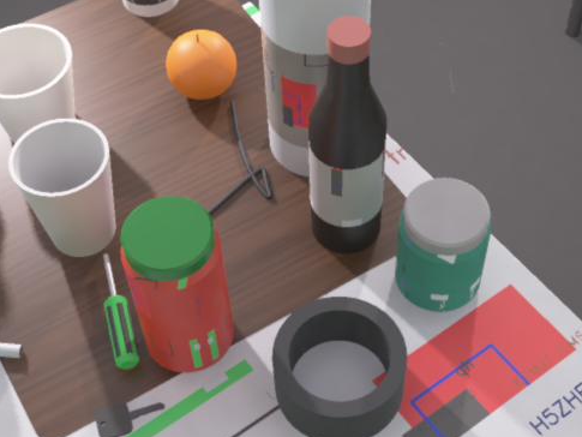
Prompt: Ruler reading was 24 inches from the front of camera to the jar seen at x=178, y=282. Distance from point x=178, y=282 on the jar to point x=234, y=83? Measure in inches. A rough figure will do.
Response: about 11 inches

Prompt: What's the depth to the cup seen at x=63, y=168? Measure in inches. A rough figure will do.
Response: about 30 inches

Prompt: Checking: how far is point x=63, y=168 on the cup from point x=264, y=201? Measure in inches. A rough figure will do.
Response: about 6 inches

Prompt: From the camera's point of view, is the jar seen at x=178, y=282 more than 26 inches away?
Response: nope

